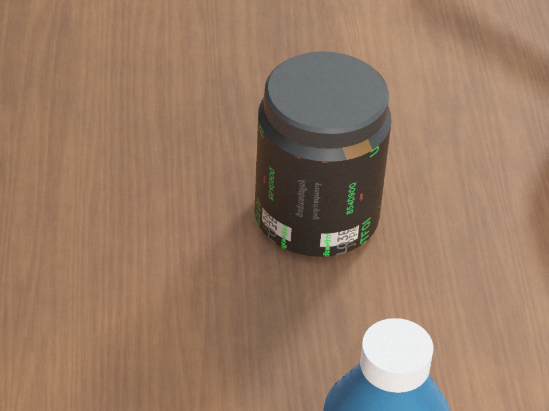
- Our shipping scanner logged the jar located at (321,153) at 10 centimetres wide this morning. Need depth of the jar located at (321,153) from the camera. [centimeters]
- 110.6 centimeters
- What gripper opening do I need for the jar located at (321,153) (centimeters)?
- 10 centimeters
